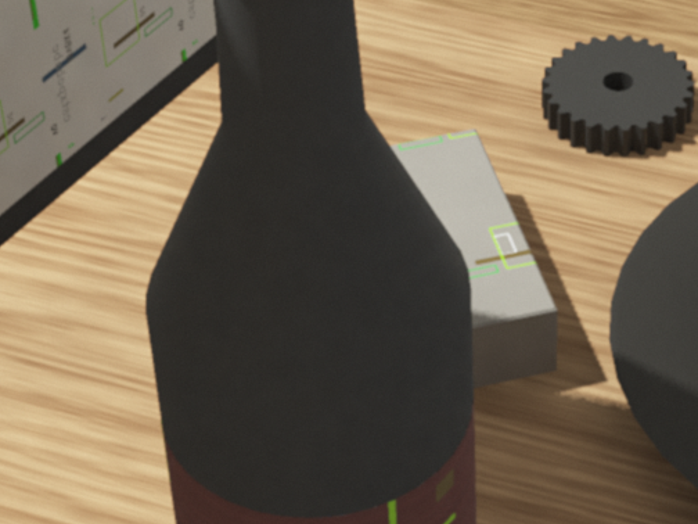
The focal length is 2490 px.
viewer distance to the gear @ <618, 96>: 89.7 cm
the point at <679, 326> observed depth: 81 cm
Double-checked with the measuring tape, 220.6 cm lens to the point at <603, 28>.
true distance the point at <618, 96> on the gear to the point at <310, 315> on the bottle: 37.5 cm
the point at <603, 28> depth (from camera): 220.6 cm
